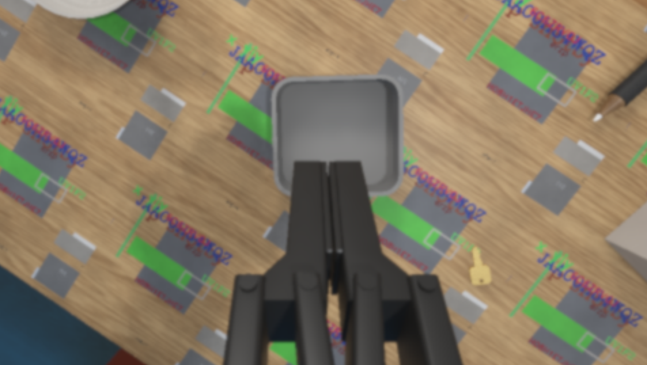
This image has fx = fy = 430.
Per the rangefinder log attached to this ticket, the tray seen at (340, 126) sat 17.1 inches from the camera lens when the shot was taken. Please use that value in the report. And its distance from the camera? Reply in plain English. It's 17.1 inches, as stated.
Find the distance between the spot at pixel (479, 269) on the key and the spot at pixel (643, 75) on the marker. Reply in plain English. It comes to 9.3 inches.
